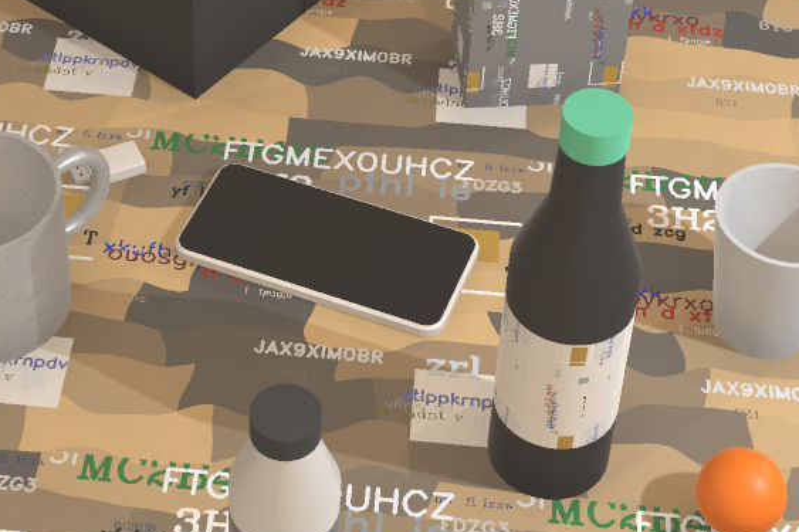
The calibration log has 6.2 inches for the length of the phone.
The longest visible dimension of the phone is 6.2 inches.
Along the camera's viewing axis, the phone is 46.4 inches out.
